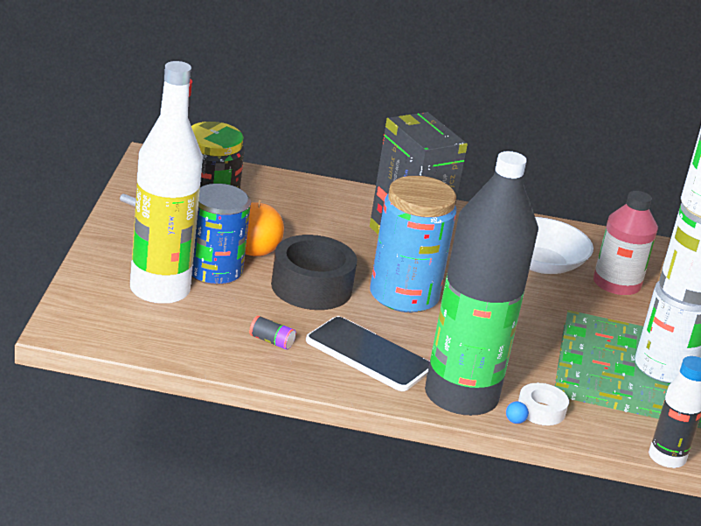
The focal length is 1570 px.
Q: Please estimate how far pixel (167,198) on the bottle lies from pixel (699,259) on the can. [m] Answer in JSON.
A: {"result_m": 0.62}
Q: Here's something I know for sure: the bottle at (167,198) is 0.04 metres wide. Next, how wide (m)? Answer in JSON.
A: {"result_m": 0.04}
